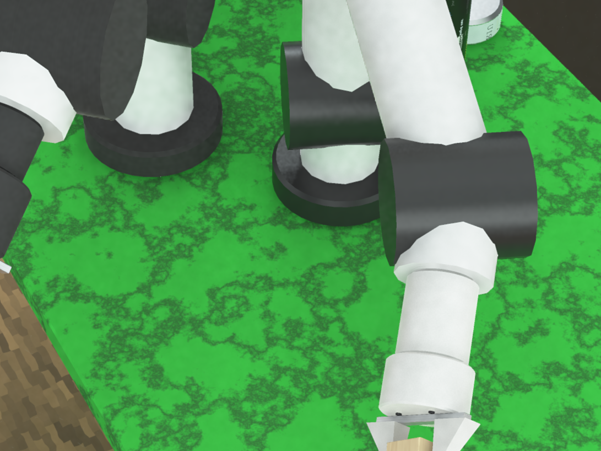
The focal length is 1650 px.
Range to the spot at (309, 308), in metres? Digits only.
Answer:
1.56
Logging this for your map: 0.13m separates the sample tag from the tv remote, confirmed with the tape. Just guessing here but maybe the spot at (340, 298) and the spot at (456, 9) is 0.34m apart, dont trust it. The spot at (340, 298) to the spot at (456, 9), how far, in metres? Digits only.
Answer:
0.32
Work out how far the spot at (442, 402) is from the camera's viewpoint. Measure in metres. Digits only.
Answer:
1.25
